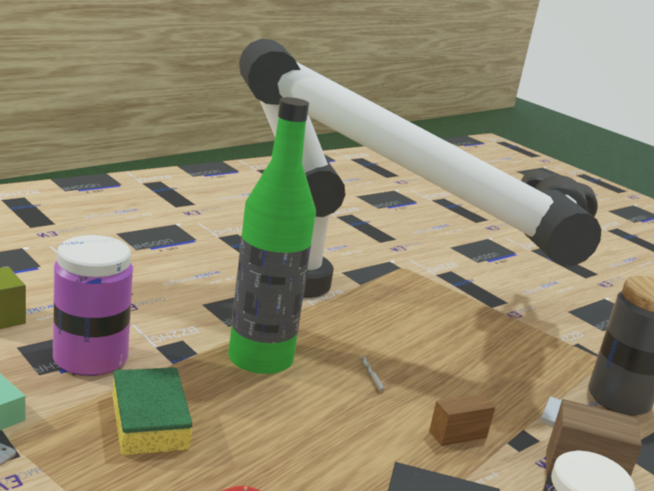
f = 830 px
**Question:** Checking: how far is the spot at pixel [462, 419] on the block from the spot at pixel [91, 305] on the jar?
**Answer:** Straight line: 0.392 m.

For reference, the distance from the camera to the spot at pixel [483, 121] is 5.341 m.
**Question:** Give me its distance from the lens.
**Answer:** The depth is 5.341 m.

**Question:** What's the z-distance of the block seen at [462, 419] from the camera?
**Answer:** Depth: 0.878 m.

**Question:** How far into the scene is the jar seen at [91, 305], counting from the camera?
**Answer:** Depth: 0.868 m.

